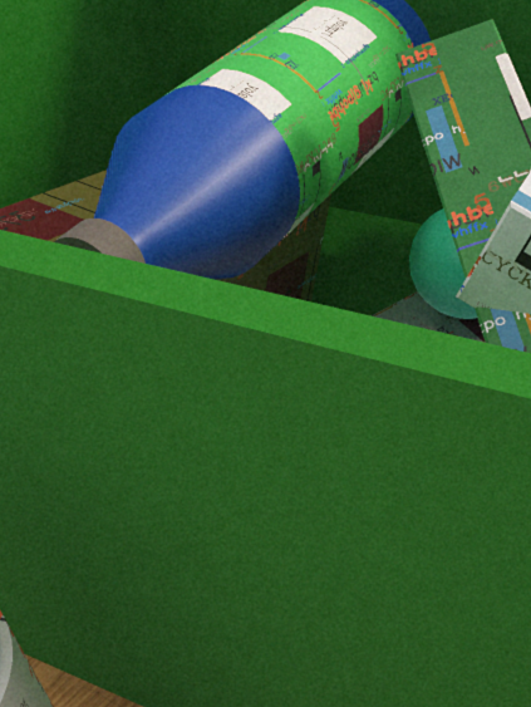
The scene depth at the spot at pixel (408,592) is 29.5 cm.
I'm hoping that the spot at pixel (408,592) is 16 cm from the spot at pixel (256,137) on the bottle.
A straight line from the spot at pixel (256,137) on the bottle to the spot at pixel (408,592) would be 16.7 cm long.
